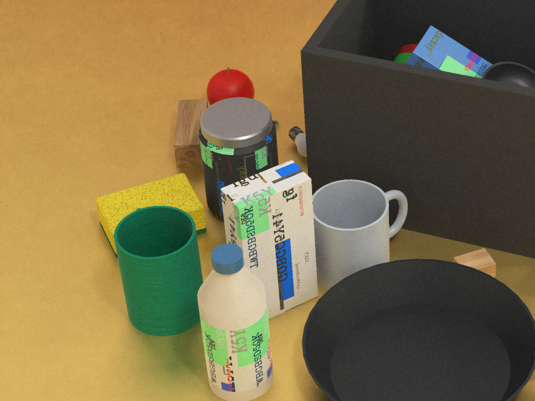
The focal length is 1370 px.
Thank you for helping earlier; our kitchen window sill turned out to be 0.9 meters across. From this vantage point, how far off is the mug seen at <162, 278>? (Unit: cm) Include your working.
Real size ≈ 8.2 cm
Endpoints: (121, 277), (200, 264)
Size in the image = √((200 - 121)² + (277 - 264)²) = 80 px
Depth = focal length × real size / size in the image = 1370 × 8.2 / 80 = 140.4 cm
